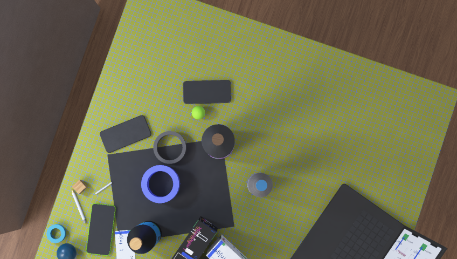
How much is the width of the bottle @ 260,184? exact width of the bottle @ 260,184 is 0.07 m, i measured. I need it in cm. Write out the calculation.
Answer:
Actual size = 7.0 cm (as stated)
Answer: 7.0 cm
